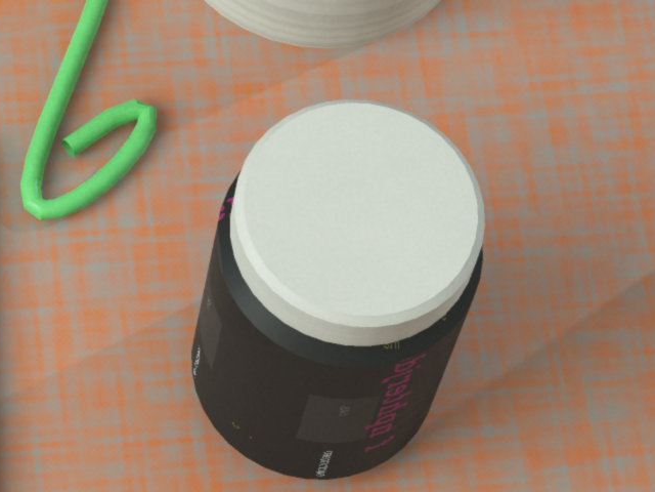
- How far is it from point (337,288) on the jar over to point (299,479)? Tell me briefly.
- Around 10 centimeters, point to point.
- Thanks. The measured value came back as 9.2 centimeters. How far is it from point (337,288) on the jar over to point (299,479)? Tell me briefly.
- It comes to 9.2 centimeters.
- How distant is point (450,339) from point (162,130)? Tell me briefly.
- Straight line: 12.1 centimeters.
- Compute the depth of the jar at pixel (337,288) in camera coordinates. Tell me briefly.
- The depth is 66.8 centimeters.
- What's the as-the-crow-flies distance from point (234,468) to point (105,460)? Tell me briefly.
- I get 3.1 centimeters.
